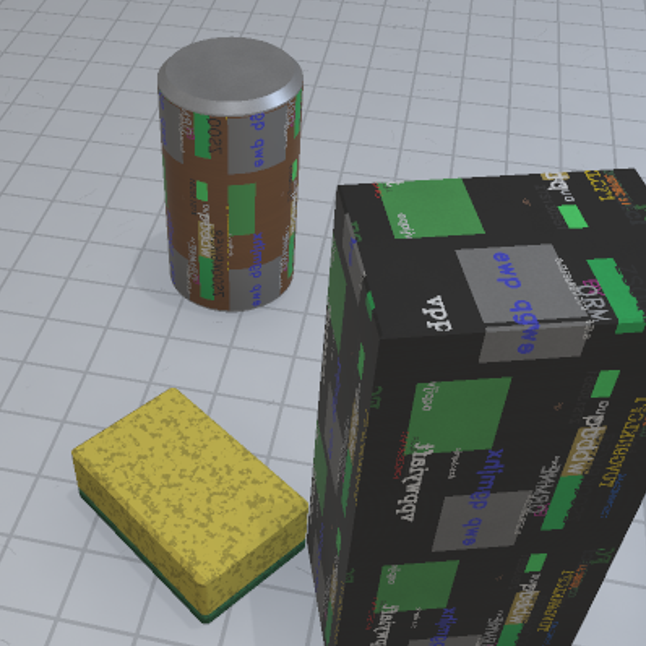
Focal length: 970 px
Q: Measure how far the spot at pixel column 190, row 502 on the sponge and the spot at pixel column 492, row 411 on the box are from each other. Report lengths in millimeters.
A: 156 millimeters.
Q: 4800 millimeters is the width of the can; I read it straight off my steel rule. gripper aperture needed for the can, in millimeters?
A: About 62 millimeters, going by the photo. Is 4800 millimeters a typo?
